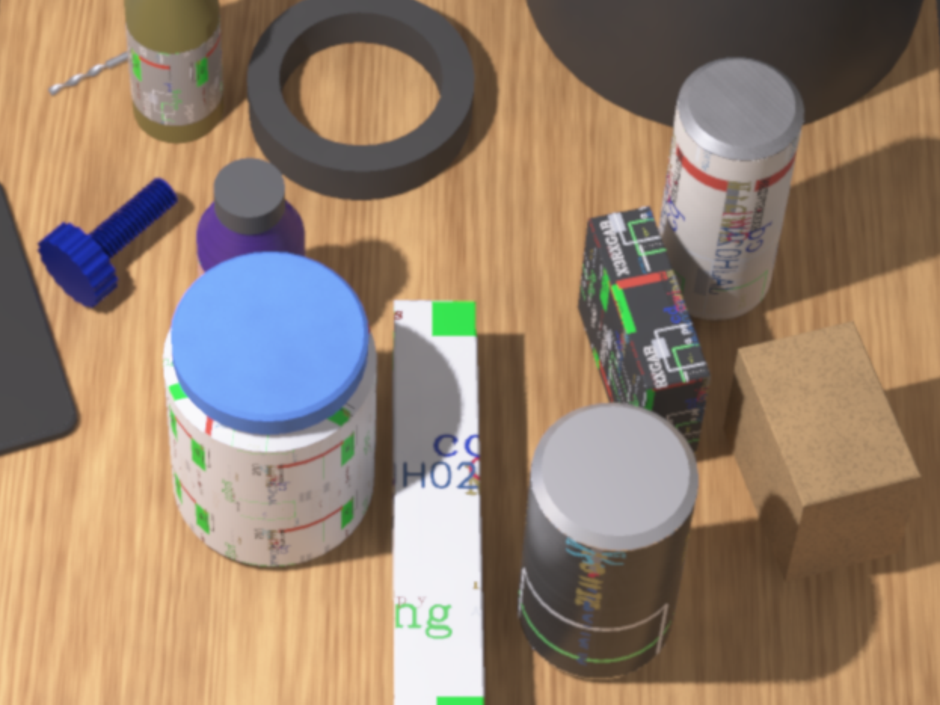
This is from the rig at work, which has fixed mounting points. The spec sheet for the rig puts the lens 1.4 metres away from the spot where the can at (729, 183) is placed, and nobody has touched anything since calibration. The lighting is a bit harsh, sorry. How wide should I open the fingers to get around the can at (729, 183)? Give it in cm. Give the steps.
Depth: about 140.0 cm (your figure)
Endpoints: (665, 179), (786, 198)
Size in the image = sqrt((786 - 665)^2 + (198 - 179)^2) = 122 px
Focal length: about 3270 px
Physical size = depth * size in the image / focal length = 140.0 * 122 / 3270 = 5.2 cm
